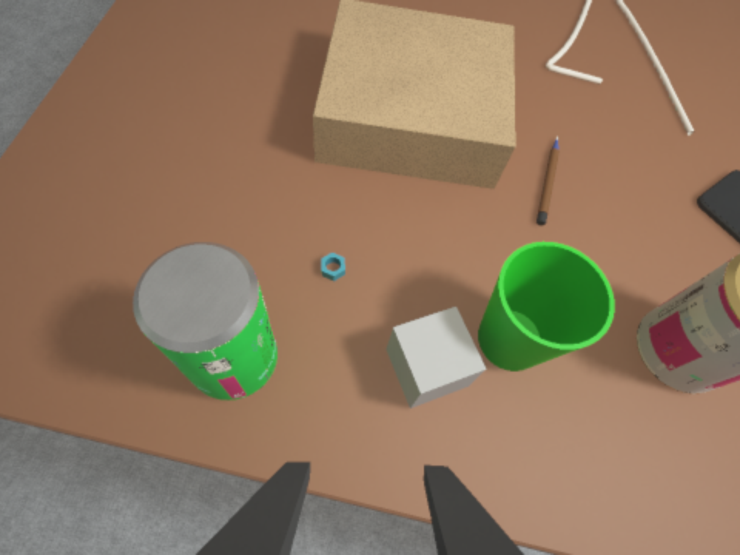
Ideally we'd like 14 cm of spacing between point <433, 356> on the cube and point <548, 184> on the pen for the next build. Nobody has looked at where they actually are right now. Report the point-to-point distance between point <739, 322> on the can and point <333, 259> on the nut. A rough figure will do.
29 cm

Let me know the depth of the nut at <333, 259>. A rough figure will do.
41 cm

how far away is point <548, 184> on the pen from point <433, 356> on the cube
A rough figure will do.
23 cm

